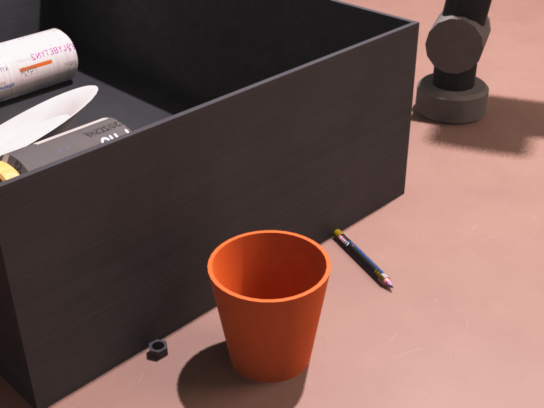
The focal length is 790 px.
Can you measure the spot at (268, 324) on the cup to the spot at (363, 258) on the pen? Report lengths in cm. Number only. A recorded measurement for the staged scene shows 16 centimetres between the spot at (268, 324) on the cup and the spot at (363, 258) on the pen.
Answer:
16
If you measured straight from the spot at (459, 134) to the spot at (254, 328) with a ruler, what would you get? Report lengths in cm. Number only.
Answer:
41.5
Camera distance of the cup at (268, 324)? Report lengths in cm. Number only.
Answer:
46.7
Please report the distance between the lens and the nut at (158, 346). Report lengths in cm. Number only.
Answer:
53
